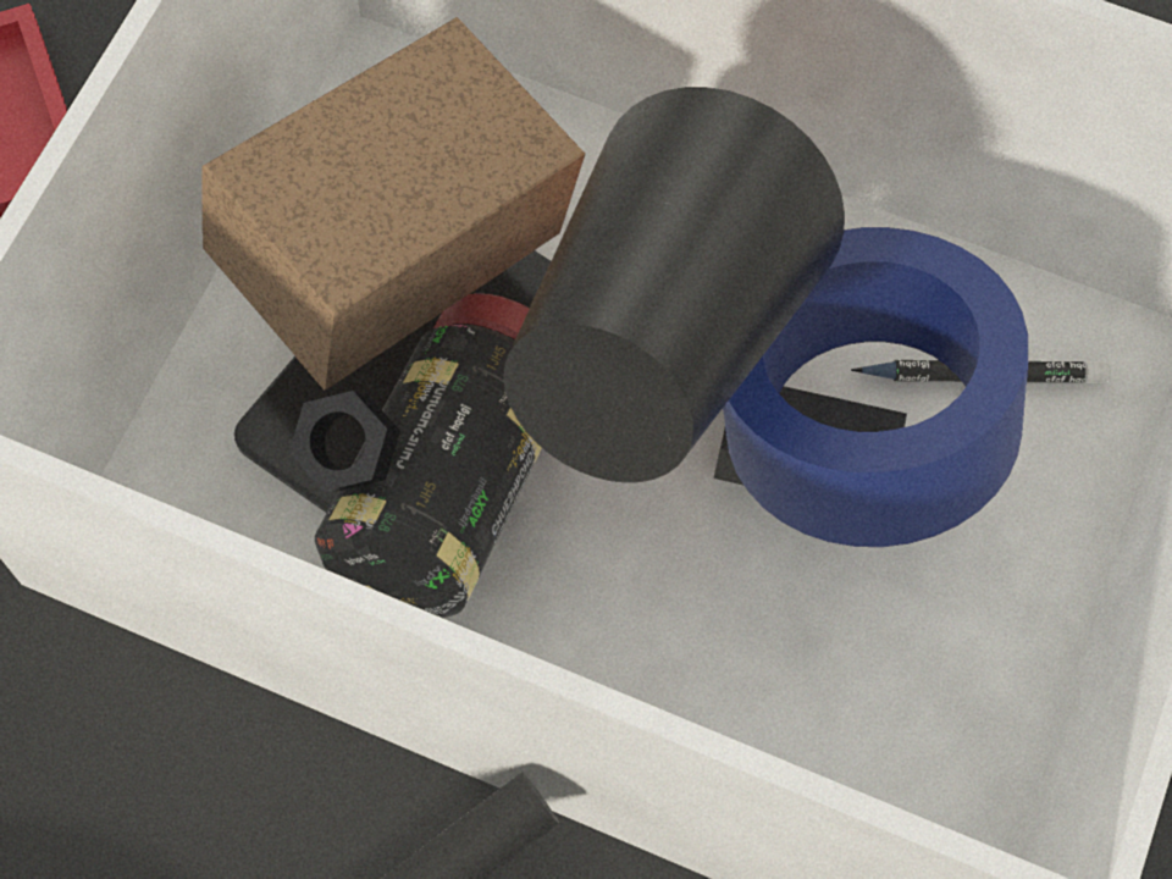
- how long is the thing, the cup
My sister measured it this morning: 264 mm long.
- 264 mm
